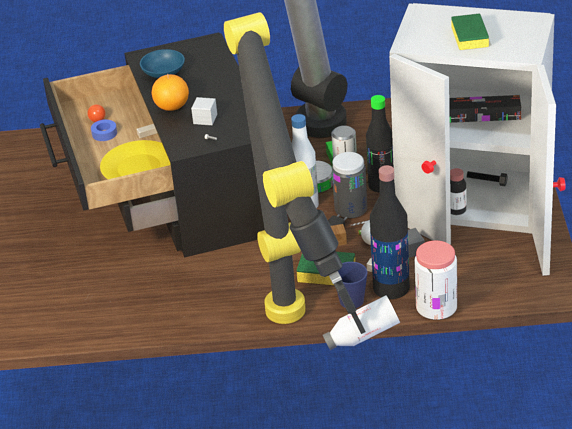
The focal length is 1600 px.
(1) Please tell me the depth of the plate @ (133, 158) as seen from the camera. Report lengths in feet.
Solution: The camera is 11.3 ft from the plate @ (133, 158).
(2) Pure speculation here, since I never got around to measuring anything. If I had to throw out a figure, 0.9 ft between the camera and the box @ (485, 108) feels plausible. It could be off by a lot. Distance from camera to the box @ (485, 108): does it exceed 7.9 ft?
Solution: yes
